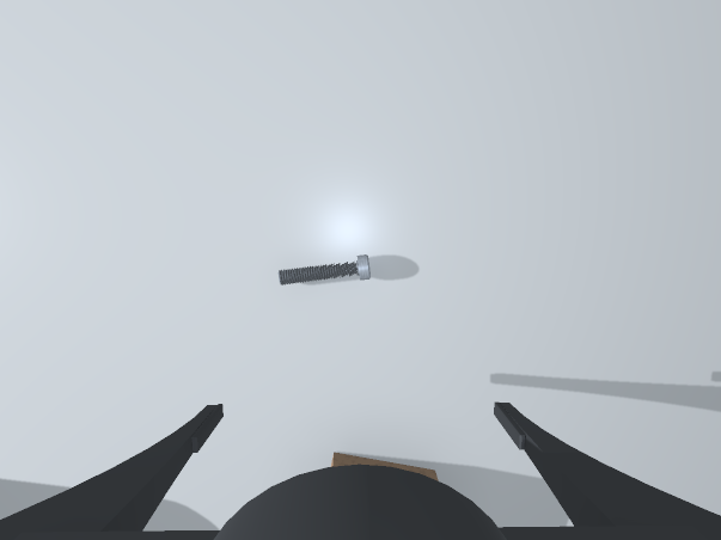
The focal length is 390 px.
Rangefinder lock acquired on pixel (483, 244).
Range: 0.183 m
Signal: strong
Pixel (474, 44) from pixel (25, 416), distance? 0.27 m.
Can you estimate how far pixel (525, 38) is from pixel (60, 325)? 0.245 m.
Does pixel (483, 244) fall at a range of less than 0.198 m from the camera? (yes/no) Yes.
